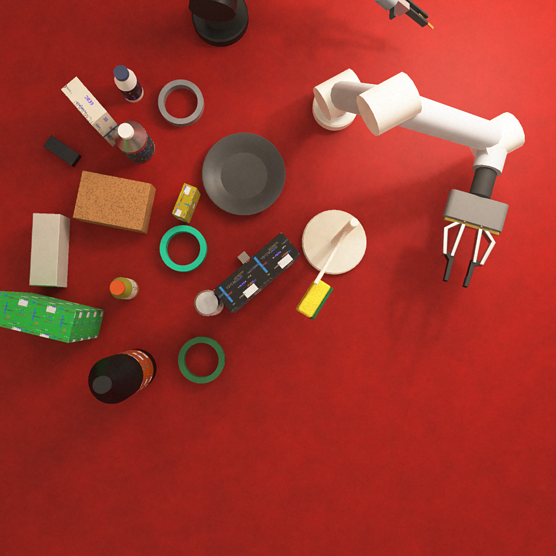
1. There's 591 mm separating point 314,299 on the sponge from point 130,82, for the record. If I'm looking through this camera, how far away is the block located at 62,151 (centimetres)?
138.9
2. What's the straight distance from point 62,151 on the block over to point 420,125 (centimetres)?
75.1
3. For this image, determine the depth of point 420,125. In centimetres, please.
110.2
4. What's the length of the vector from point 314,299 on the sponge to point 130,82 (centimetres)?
59.1
